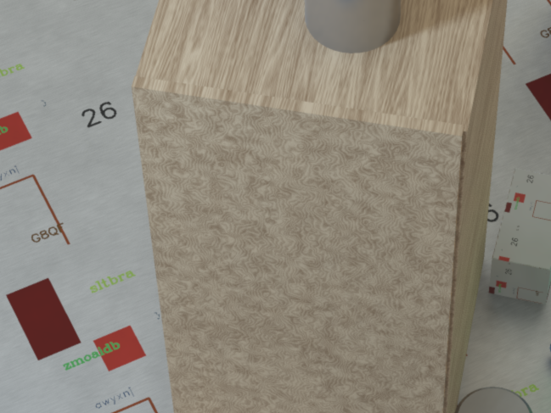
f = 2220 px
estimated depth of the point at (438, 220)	1.89 m.
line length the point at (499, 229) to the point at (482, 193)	0.21 m.
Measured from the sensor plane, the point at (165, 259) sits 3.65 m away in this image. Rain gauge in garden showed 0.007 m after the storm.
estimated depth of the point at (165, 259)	3.65 m.
